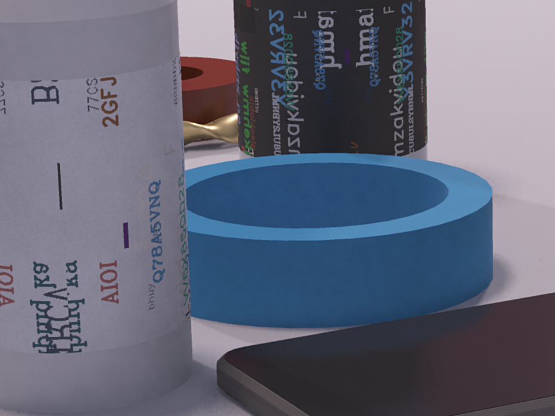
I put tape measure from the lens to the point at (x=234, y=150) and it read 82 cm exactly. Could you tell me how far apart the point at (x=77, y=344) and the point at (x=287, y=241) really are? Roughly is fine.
8 cm
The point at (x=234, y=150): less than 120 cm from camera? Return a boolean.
true
